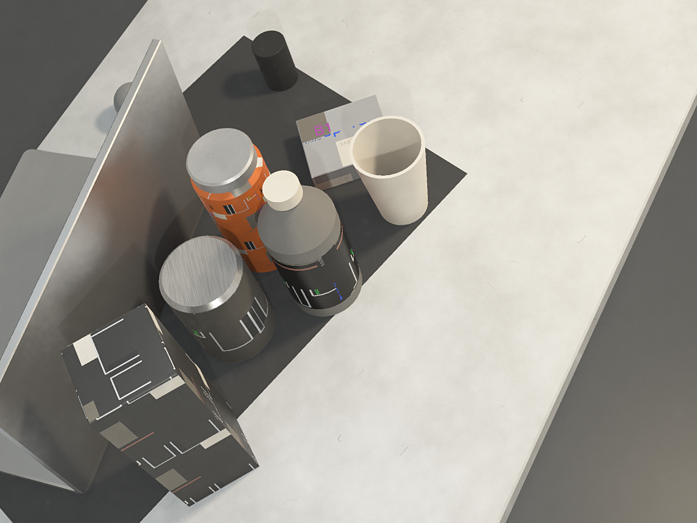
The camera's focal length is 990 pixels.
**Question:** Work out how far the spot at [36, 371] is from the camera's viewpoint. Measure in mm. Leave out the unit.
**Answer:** 736

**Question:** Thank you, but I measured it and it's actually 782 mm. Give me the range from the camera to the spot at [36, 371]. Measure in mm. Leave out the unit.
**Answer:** 782

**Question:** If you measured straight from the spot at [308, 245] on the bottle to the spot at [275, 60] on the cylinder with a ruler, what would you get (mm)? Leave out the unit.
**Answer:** 300

